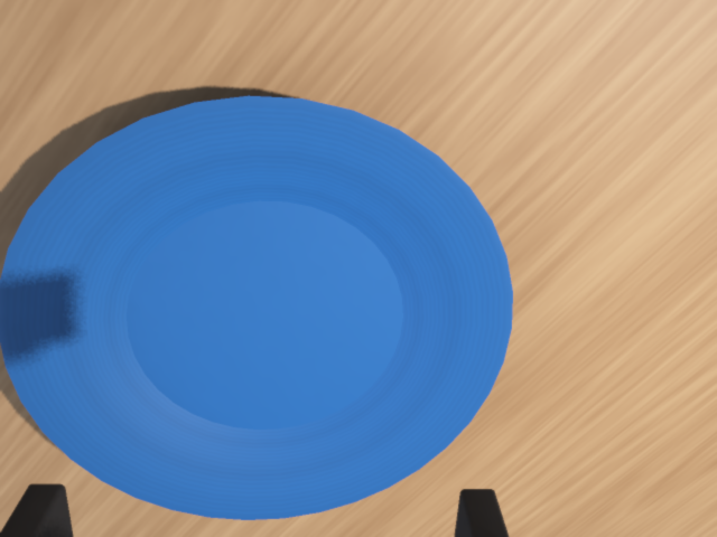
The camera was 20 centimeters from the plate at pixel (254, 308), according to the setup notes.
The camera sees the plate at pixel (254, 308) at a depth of 20 centimeters.
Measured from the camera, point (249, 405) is 21.8 centimeters away.
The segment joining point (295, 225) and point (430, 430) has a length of 8.6 centimeters.
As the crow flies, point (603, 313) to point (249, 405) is 12.2 centimeters.
